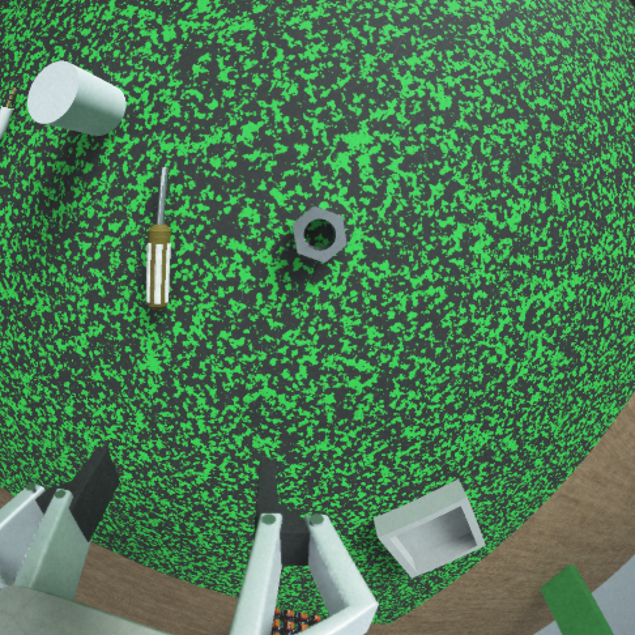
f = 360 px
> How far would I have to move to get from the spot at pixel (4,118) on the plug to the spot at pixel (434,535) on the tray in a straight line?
0.476 m
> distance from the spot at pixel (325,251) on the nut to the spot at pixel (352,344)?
Looks like 0.062 m.
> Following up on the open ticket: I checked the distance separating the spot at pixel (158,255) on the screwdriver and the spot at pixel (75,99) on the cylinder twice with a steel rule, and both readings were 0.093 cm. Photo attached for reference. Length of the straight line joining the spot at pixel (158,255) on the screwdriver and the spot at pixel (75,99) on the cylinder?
That 0.093 cm doesn't fit this picture. I'd estimate 0.093 m.
